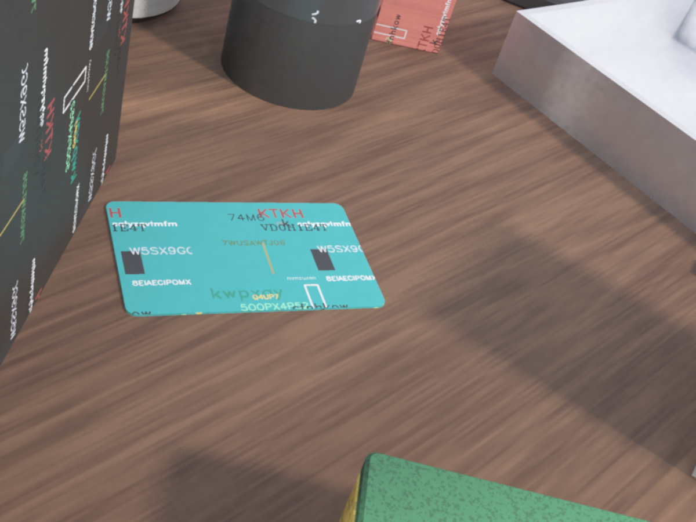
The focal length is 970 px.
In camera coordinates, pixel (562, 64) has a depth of 44 cm.
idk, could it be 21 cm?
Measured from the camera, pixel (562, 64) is 44 cm away.
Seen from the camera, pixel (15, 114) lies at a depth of 21.8 cm.
